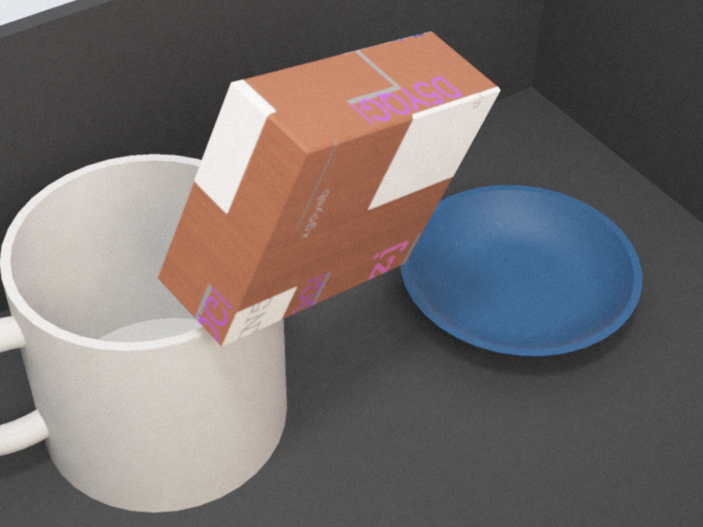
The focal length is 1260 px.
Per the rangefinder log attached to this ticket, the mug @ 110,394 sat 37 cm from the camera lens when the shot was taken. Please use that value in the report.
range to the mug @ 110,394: 37 cm
